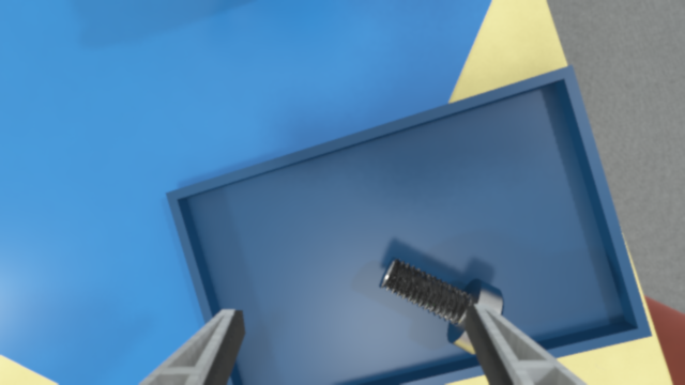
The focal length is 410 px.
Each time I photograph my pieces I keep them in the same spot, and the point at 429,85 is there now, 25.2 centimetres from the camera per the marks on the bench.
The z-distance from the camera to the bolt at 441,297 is 22.7 centimetres.
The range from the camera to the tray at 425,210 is 25.2 centimetres.
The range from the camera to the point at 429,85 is 25.2 centimetres.
